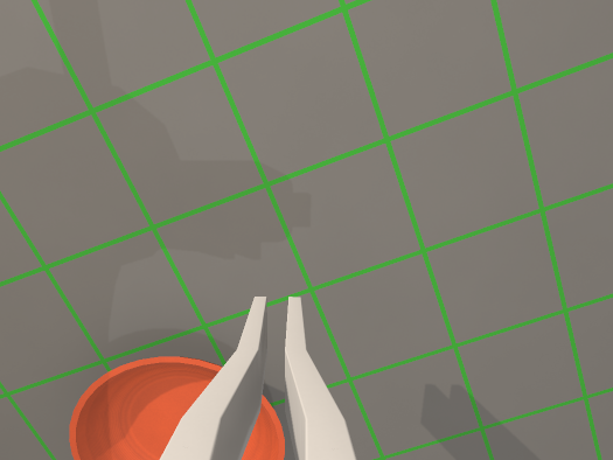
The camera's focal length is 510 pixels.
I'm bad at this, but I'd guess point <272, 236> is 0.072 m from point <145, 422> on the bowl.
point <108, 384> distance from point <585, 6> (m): 0.255
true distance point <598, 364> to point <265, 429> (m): 0.166
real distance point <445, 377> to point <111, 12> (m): 0.22
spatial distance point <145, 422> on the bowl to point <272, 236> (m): 0.118
